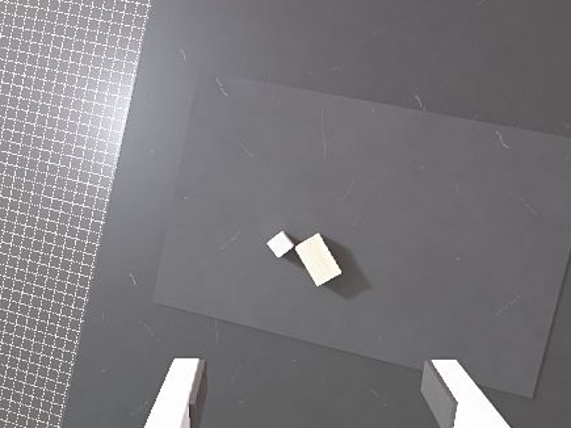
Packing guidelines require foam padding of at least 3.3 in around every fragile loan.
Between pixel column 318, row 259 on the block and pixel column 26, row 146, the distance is 46 in.
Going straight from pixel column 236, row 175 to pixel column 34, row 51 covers 45 in.
